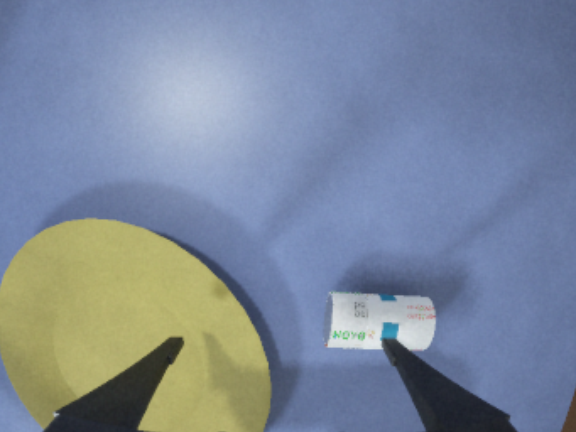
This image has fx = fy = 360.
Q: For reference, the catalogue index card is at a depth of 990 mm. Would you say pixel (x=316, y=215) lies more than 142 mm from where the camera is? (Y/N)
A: Y
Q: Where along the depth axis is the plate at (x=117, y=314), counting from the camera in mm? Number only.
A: 213
